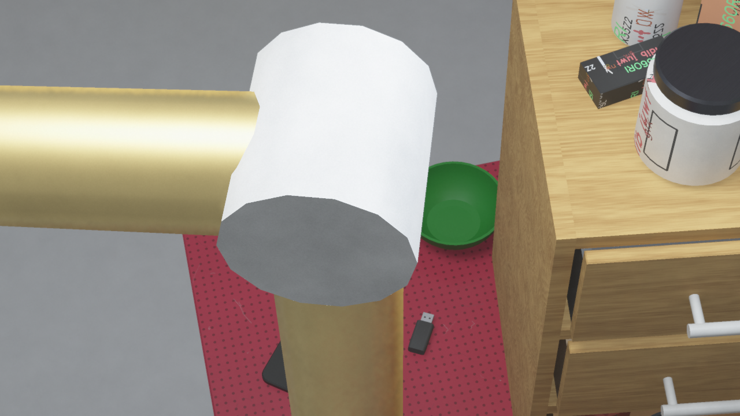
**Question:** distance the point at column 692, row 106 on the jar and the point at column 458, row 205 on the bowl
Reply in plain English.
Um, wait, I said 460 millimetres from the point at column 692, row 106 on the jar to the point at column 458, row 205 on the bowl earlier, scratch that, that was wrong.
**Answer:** Close to 600 millimetres.

